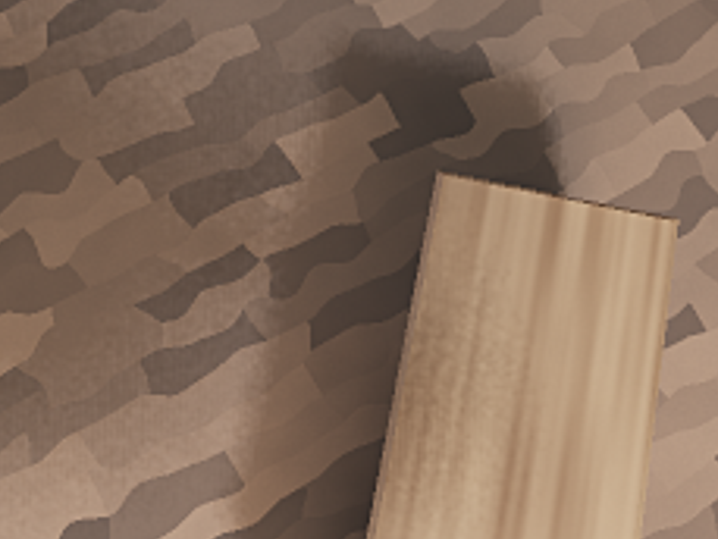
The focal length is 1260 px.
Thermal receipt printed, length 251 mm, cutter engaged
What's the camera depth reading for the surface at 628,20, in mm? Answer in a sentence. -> It's 317 mm away.
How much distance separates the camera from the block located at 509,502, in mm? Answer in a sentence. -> It's about 200 mm away.
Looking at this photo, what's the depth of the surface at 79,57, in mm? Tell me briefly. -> About 308 mm.
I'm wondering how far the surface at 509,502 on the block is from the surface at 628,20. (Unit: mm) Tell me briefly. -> Straight line: 160 mm.
